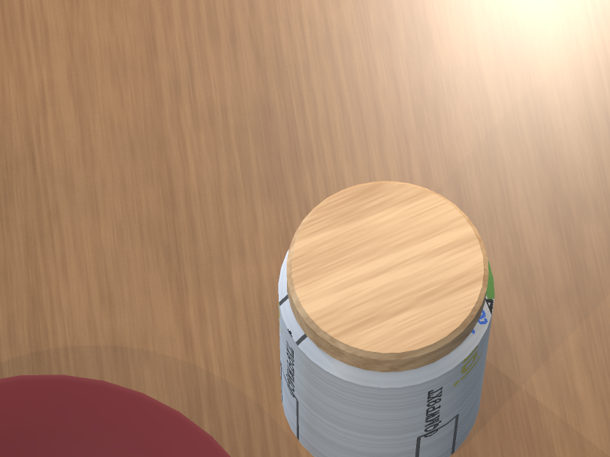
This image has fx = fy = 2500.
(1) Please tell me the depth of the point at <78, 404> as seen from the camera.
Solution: About 106 cm
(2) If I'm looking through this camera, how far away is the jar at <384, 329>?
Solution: About 96.5 cm
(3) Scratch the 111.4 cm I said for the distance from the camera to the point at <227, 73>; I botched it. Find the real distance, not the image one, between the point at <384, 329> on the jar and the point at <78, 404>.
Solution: About 16.2 cm
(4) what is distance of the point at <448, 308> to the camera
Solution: About 97 cm
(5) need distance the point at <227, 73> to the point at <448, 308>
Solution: About 23.7 cm
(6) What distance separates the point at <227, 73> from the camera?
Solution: About 116.2 cm
